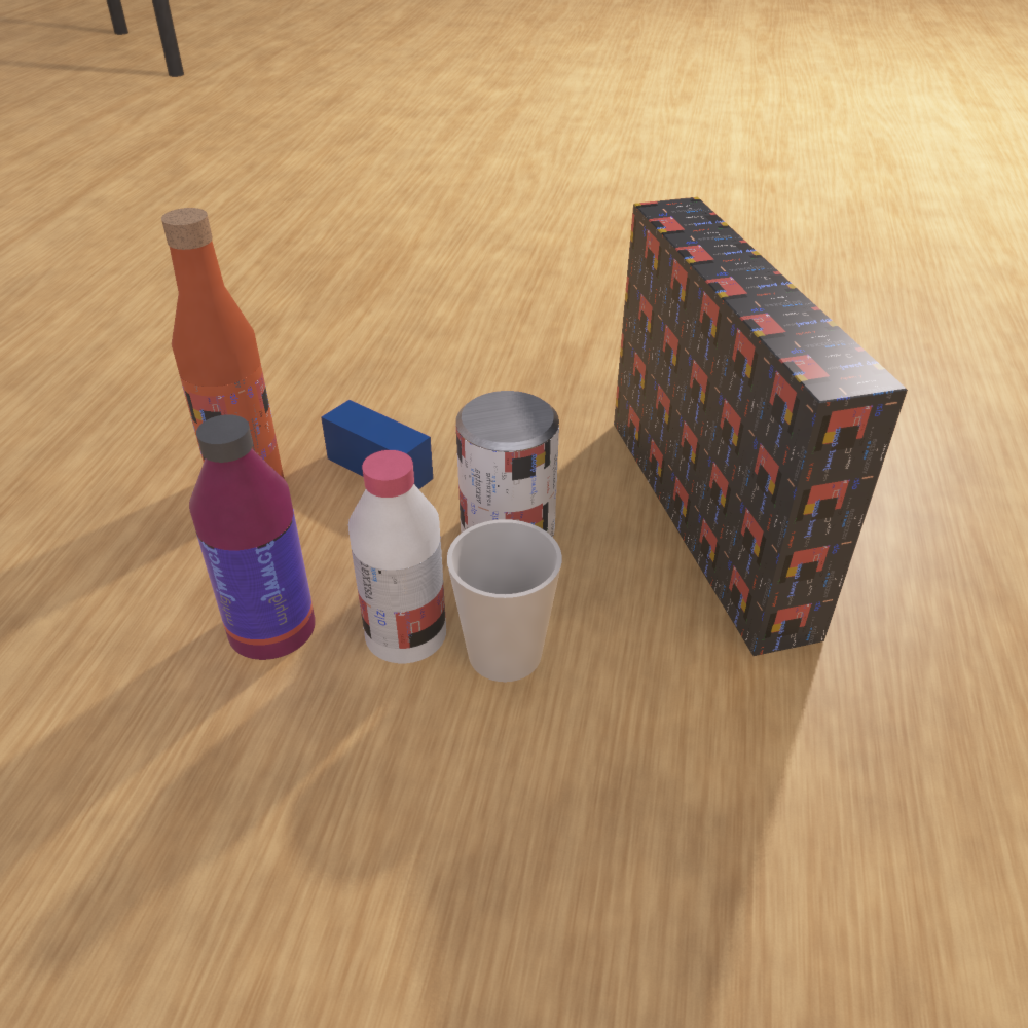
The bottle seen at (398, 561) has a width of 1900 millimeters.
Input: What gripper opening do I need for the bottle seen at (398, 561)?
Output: I think there's been a mix-up: it looks like 55 millimeters, not 1900 millimeters.
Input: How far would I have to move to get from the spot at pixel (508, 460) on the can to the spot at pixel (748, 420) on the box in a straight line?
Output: 163 millimeters
